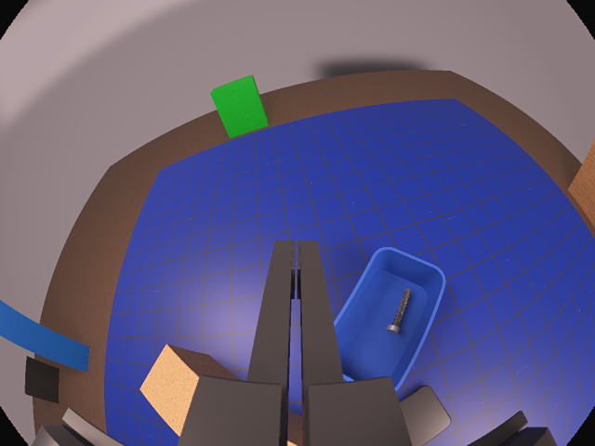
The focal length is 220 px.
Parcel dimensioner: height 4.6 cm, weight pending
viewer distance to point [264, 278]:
32.9 cm
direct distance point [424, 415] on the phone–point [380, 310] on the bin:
15.8 cm
